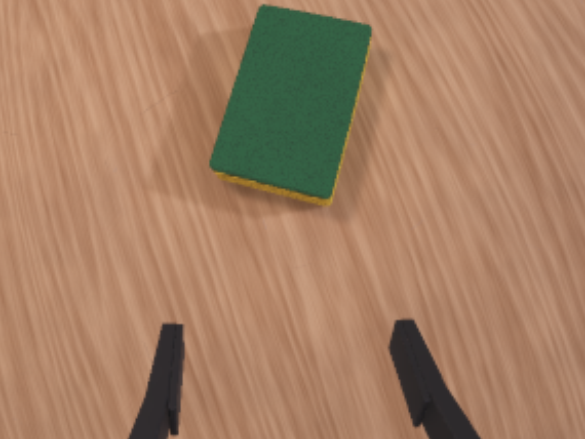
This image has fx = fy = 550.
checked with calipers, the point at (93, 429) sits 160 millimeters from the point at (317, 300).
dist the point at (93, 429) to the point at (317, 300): 160 millimeters
